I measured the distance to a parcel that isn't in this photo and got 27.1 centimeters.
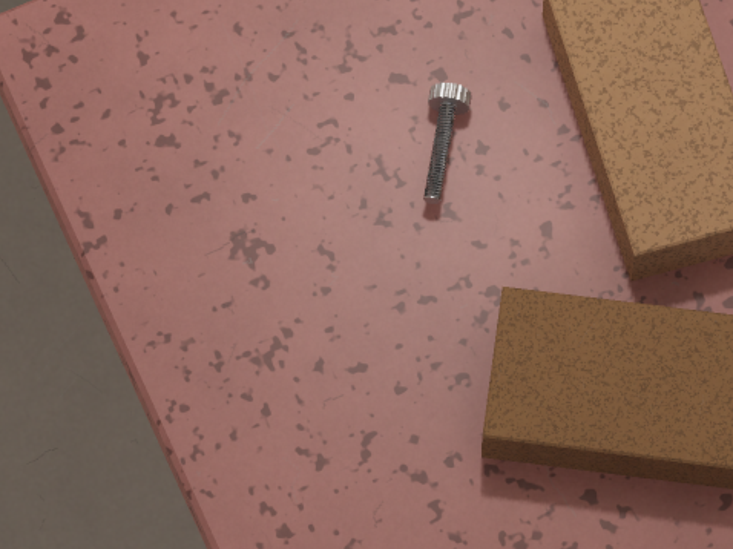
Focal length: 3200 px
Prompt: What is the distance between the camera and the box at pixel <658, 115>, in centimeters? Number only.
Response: 106.5

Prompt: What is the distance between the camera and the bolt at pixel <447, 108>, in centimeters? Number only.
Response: 108.3

